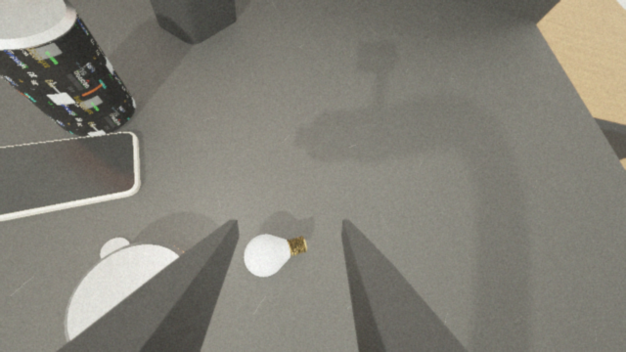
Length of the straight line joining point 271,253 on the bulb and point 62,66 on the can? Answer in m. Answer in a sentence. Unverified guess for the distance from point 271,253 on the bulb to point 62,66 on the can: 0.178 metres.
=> Measured point to point, point 271,253 on the bulb and point 62,66 on the can are 0.226 metres apart.
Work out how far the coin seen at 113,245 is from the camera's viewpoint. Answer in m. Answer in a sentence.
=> Relative to the camera, the coin seen at 113,245 sits at a depth of 0.213 metres.
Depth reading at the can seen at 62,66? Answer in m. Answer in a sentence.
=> The camera is separated from the can seen at 62,66 by 0.188 metres.
